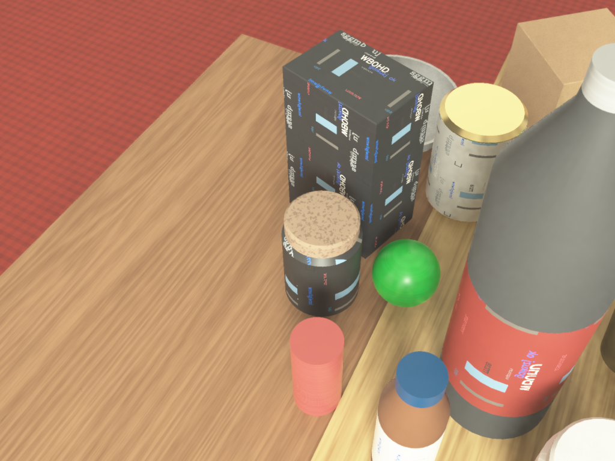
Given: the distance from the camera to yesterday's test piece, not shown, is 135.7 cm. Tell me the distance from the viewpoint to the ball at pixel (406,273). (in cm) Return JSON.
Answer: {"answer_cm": 55.3}
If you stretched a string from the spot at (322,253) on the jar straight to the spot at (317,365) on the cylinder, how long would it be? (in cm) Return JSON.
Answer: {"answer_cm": 8.9}
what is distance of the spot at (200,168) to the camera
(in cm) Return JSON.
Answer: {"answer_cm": 70.4}
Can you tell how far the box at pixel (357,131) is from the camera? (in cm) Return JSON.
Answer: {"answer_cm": 52.4}
